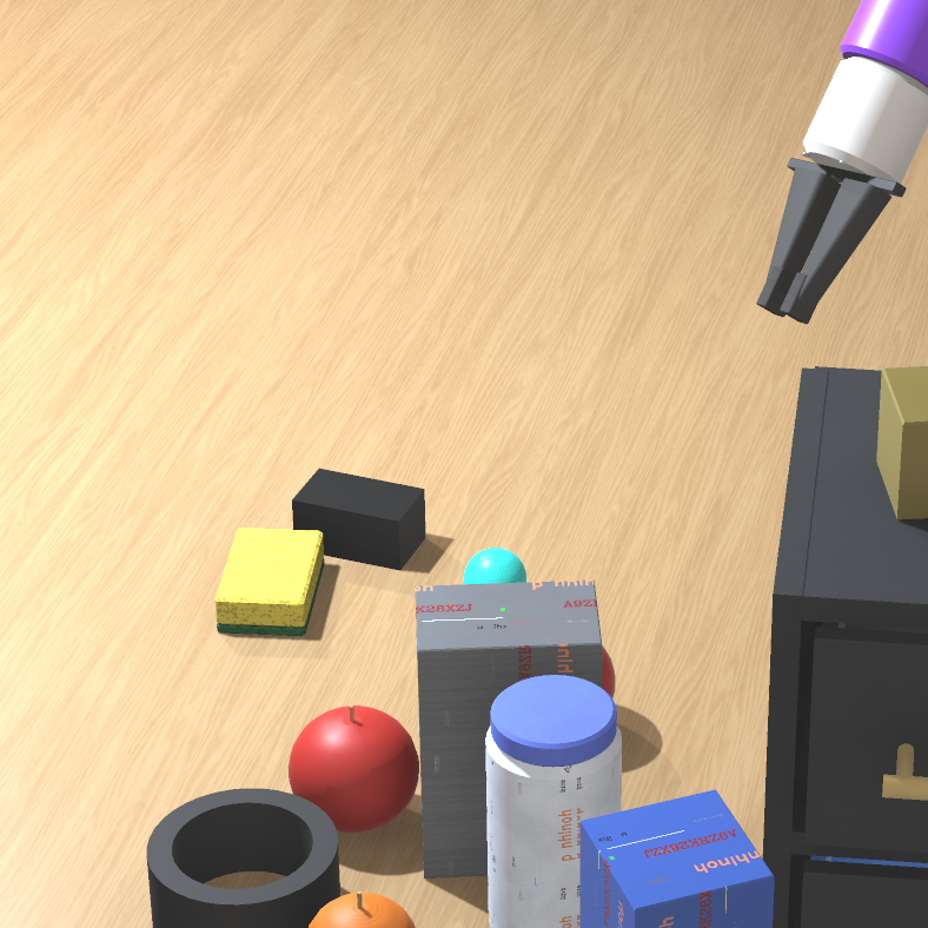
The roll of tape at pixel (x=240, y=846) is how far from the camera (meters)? 1.81 m
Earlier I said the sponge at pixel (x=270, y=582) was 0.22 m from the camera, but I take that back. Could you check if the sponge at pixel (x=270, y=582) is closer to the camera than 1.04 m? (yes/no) no
